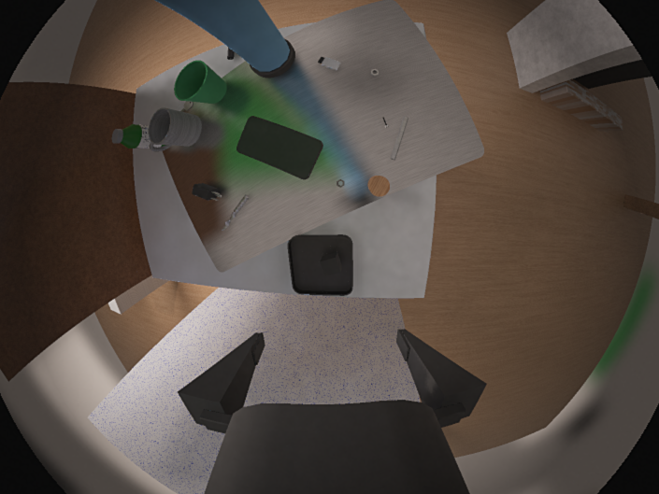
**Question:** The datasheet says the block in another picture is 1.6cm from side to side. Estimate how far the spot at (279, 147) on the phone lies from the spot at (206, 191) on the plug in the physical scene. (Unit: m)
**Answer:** 0.169 m.

